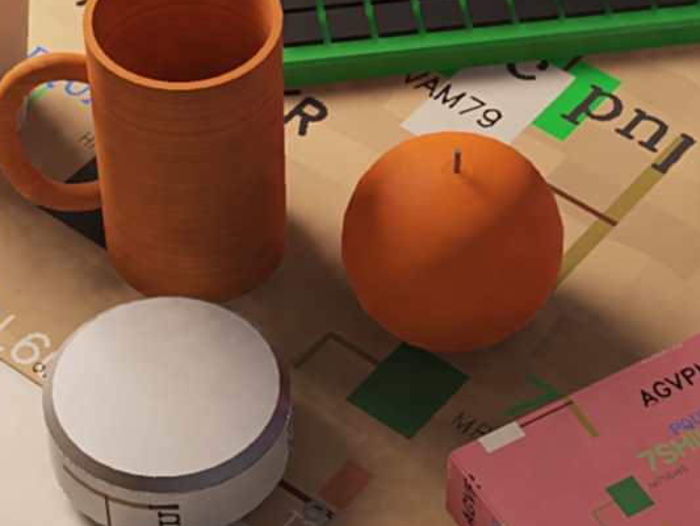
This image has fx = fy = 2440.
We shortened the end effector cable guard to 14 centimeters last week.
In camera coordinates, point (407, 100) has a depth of 97 centimeters.
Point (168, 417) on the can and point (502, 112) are 22 centimeters apart.
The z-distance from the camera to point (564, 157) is 95 centimeters.
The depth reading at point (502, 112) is 96 centimeters.
